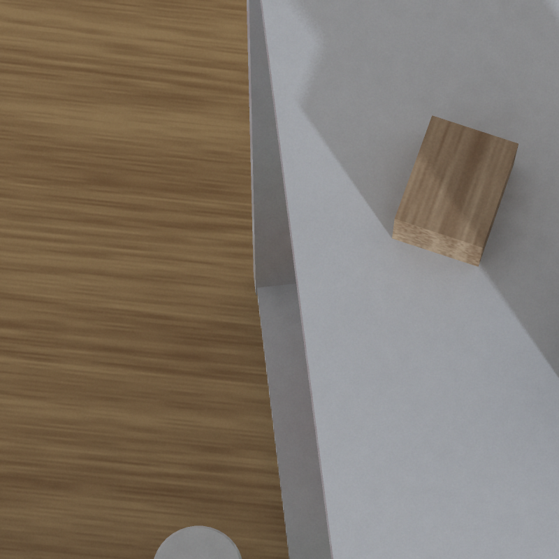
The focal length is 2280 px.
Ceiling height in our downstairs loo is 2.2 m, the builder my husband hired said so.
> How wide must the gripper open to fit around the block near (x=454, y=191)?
Around 0.025 m
